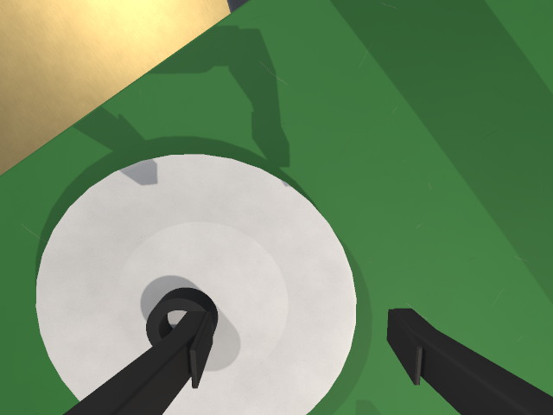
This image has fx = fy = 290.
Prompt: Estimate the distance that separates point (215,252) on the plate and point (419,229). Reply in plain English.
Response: Around 165 mm.

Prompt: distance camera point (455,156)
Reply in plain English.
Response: It's roughly 226 mm from the lens.

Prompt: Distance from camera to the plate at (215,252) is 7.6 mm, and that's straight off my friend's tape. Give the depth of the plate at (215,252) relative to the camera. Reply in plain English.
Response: About 231 mm, going by the photo. Is 7.6 mm a typo?

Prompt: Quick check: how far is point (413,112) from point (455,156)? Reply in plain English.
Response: Somewhere around 48 mm.

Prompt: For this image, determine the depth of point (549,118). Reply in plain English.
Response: Approximately 222 mm.

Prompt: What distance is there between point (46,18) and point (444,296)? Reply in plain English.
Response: It's about 1238 mm.

